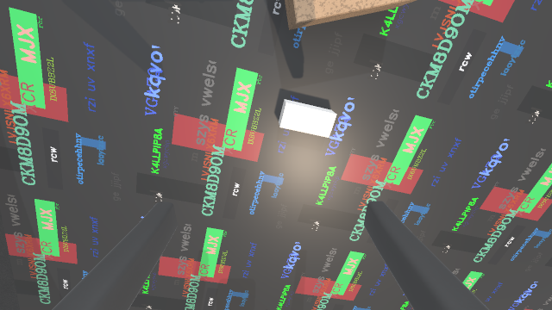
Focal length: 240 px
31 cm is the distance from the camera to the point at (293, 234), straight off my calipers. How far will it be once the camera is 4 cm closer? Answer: 27 cm
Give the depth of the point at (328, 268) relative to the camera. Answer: 33.6 cm
